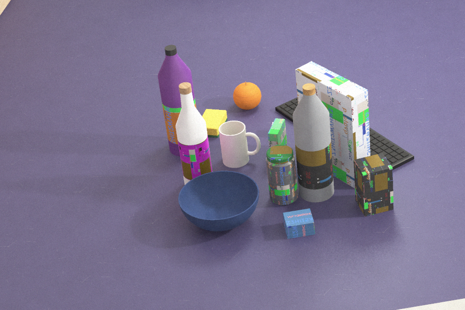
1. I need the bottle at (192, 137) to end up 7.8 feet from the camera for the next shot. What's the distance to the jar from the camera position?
8.9 feet
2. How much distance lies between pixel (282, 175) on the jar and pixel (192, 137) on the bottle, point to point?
0.8 feet
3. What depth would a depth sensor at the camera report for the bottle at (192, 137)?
9.1 feet
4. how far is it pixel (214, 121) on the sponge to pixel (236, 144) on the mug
0.7 feet
